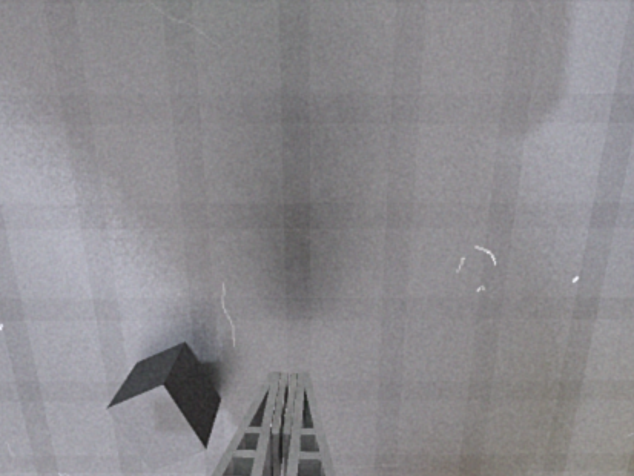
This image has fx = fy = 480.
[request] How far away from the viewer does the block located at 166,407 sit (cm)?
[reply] 15.4
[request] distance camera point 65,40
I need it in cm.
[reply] 14.8
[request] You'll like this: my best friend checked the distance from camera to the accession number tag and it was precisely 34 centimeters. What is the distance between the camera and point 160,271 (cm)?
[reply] 17
